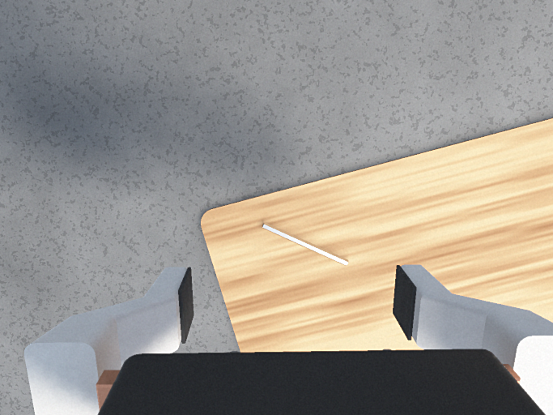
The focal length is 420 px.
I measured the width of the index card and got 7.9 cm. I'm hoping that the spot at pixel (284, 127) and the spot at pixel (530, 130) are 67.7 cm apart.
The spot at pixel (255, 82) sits 22.6 cm from the camera.
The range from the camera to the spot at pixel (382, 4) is 21.8 cm.
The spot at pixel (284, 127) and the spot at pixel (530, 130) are 13.4 cm apart.
